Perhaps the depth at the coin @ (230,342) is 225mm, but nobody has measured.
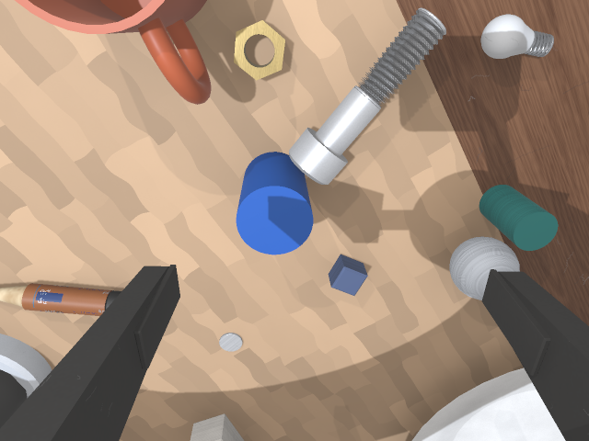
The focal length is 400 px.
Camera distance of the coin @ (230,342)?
311mm

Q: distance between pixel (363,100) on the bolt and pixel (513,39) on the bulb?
82mm

